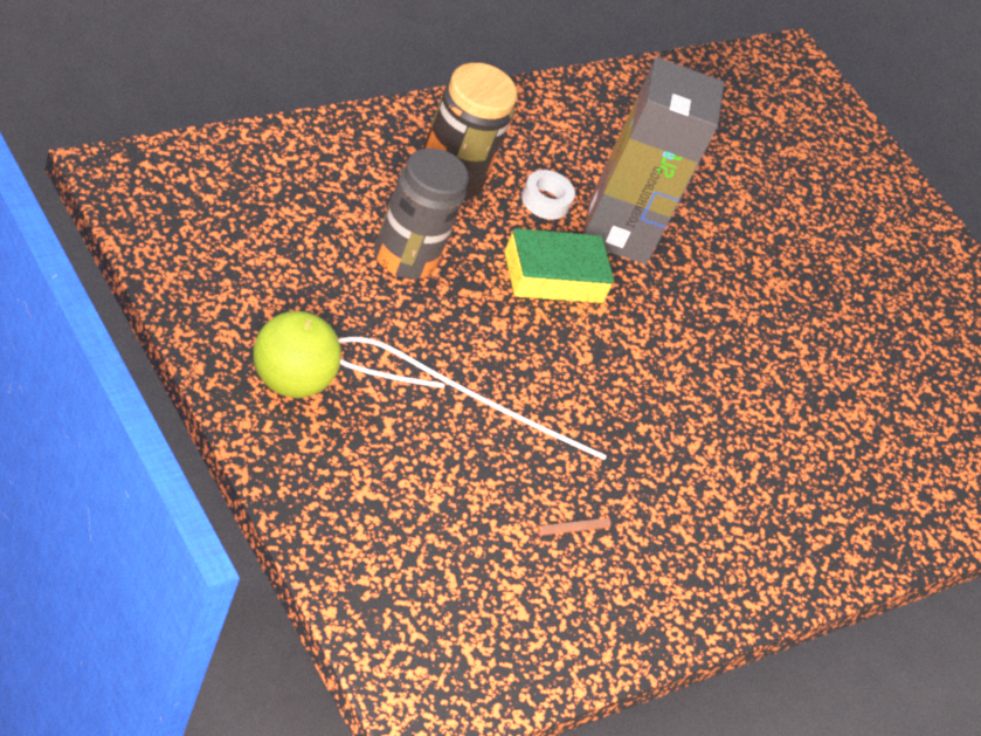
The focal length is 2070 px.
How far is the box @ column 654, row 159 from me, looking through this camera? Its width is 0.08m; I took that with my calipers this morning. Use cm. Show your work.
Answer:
True span = 8.0 cm (given)
Edge pixels: (615, 143), (690, 178)
Span in the image = √((690 - 615)² + (178 - 143)²) = 83 px
Depth = focal length · true span / span in the image = 2070 · 8.0 / 83 = 199.5 cm
